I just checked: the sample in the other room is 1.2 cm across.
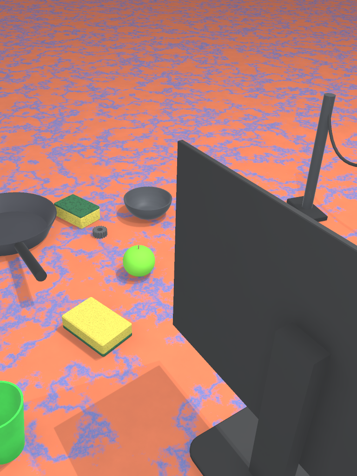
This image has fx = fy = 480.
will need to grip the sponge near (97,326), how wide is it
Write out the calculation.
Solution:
Distance from the camera ≈ 87.8 cm
Endpoints: (84, 343), (109, 308)
Size in pixels = sqrt((109 - 84)^2 + (343 - 308)^2) = 43 px
True size = distance from the camera * size in pixels / focal length = 87.8 * 43 / 480 = 7.9 cm
